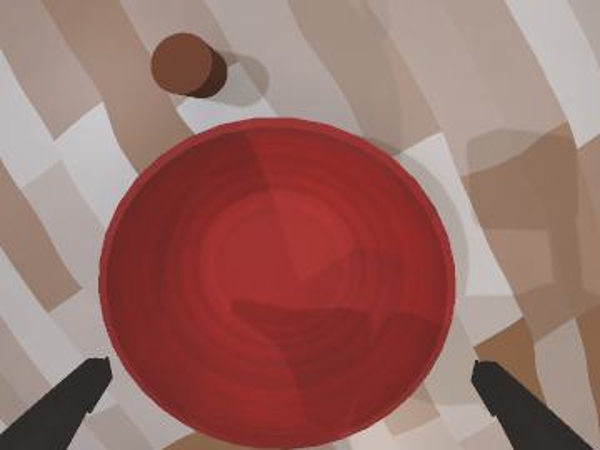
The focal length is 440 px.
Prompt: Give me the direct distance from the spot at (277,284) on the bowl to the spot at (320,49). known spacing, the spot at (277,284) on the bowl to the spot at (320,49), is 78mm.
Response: Straight line: 78mm.

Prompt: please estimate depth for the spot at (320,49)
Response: The depth is 133mm.

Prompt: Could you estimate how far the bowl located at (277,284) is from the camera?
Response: 147mm.

